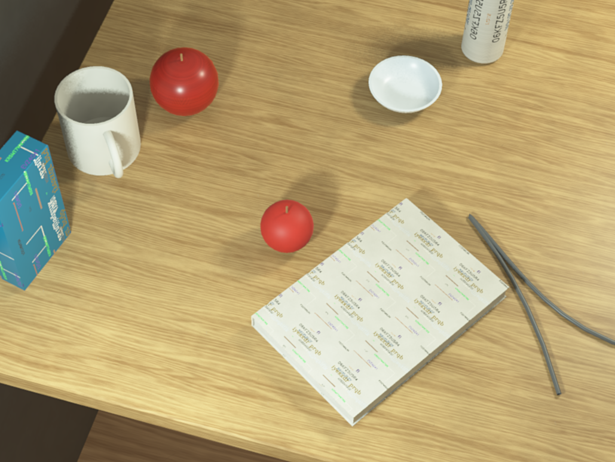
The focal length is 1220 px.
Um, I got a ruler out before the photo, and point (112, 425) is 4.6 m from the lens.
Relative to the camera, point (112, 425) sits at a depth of 4.6 m.
